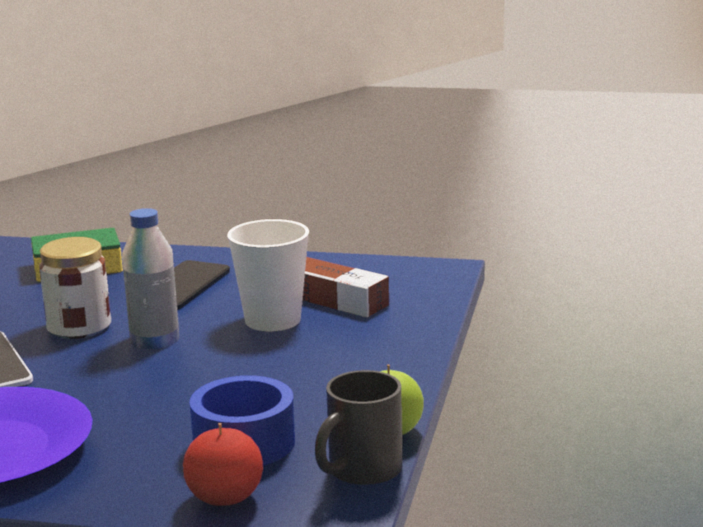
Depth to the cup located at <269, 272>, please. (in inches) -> About 57.3 inches from the camera.
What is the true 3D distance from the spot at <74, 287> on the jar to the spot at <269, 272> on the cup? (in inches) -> It comes to 8.6 inches.
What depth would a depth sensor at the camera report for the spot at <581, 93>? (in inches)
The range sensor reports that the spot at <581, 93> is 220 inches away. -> 220 inches, going by the figure you gave.
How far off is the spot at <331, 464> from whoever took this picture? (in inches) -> Depth: 45.1 inches.
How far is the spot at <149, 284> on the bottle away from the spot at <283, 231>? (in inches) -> I get 7.2 inches.
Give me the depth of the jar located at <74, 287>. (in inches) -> Depth: 57.5 inches.
